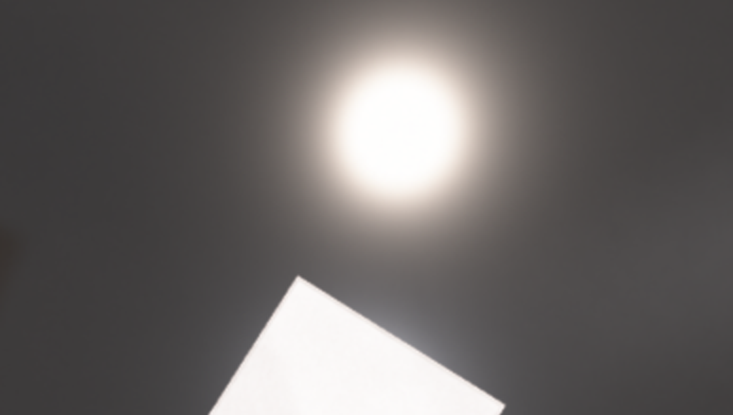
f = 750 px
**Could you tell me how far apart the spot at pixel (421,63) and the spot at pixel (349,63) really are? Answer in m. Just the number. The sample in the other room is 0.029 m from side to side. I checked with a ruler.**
0.017

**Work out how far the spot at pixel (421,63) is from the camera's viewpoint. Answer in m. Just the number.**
0.19

